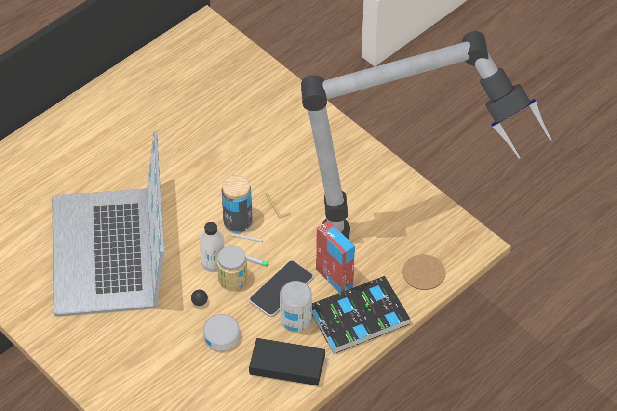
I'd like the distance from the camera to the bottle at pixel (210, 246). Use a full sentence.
Measured from the camera, the bottle at pixel (210, 246) is 13.1 feet away.
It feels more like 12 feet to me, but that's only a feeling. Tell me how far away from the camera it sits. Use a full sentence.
The bottle at pixel (210, 246) sits 13.1 feet from the camera.
